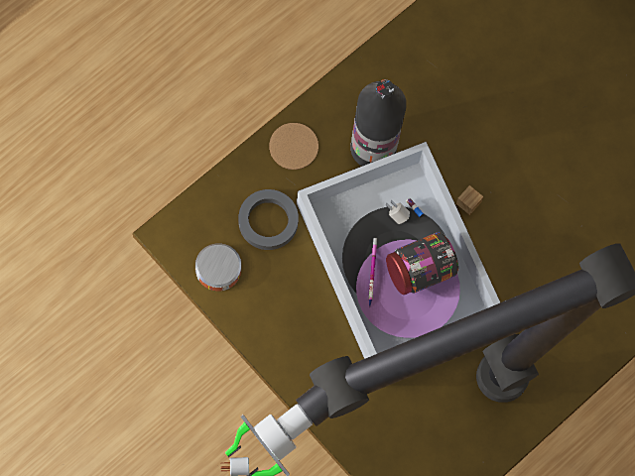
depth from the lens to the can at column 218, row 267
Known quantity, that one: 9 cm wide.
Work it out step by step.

True size ≈ 9.0 cm (from the question)
Edges: (195, 267), (240, 267)
Size in the image = 240 - 195 = 45 px
Focal length ≈ 1840 px
Distance = focal length · true size / size in the image = 1840 · 9.0 / 45 = 368.0 cm
